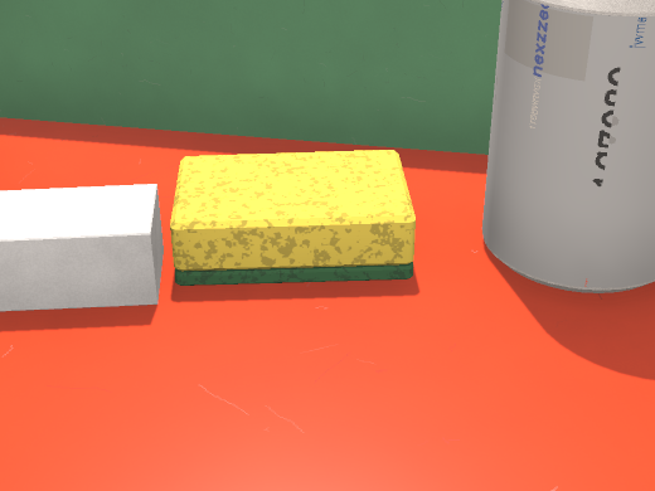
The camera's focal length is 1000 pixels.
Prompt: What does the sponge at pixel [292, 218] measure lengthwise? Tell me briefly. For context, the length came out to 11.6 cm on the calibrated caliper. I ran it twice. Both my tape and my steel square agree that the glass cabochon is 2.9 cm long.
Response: It's 11.6 cm long.

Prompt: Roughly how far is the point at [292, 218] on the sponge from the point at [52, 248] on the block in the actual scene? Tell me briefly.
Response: It comes to 11.4 cm.

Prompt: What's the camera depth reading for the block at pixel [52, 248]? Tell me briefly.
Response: The depth is 46.5 cm.

